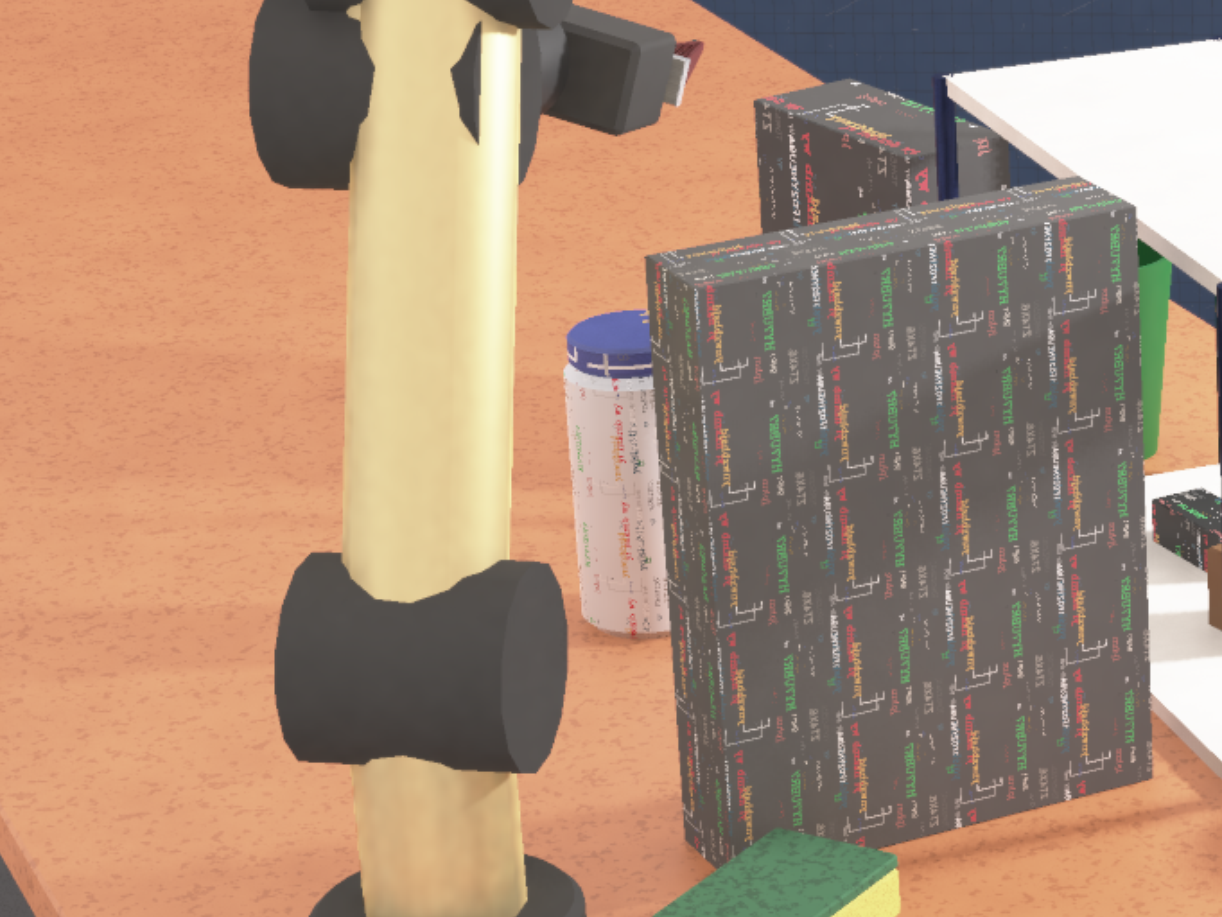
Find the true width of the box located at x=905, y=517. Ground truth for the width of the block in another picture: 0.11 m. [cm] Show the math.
Depth ≈ 194.0 cm
Opposite edges: (664, 539), (1143, 505)
Size in the image = √((1143 − 664)² + (539 − 505)²) = 480 px
Focal length ≈ 4420 px
Physical size = depth × size in the image / focal length = 194.0 × 480 / 4420 = 21.1 cm
